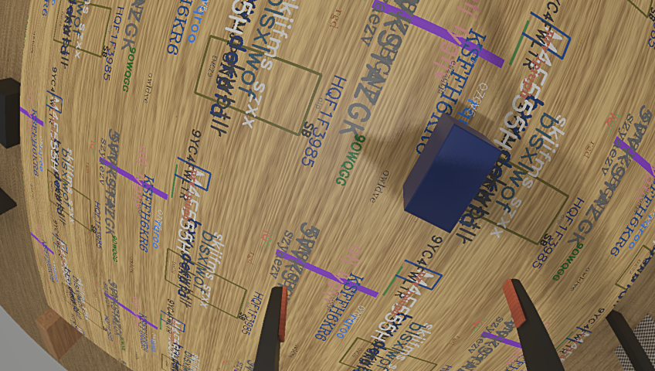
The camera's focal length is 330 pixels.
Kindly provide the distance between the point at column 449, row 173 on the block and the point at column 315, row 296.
176 millimetres
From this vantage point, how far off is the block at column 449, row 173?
186 millimetres
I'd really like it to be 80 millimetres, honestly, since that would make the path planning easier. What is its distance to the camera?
186 millimetres
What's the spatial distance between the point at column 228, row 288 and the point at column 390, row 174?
200 millimetres
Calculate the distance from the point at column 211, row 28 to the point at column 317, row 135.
118 millimetres
